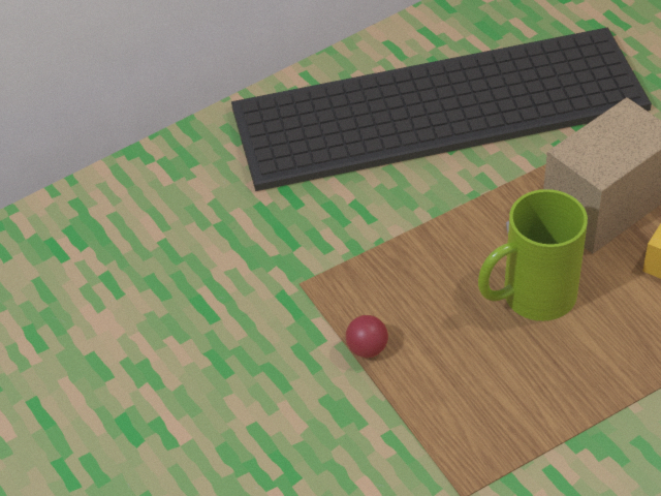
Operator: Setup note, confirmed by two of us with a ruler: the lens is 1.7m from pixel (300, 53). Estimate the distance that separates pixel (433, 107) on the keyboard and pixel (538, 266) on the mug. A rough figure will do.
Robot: approximately 0.3m
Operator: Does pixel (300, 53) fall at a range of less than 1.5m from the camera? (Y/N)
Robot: N
